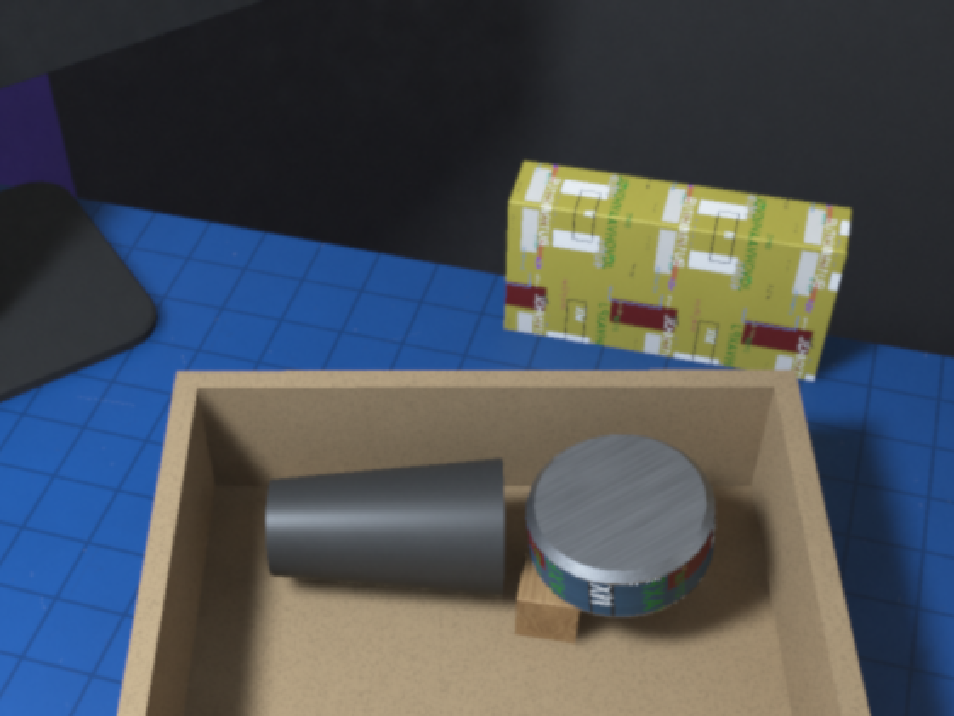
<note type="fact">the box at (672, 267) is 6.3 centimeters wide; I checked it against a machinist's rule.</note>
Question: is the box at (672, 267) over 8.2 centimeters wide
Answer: No.

